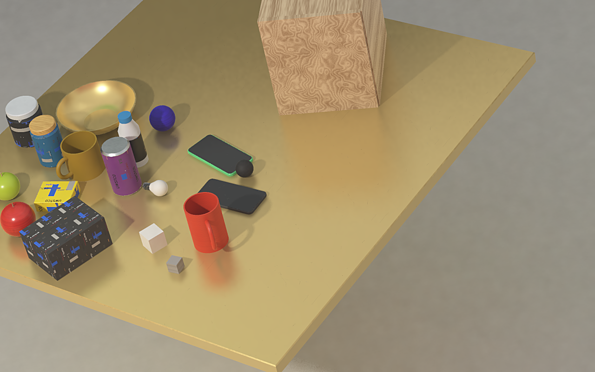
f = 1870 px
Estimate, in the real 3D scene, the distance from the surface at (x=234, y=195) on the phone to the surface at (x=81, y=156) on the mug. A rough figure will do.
about 0.4 meters
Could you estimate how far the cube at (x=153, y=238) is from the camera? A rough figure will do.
about 3.9 meters
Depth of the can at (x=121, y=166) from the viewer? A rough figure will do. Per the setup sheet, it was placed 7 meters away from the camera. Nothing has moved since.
7 meters
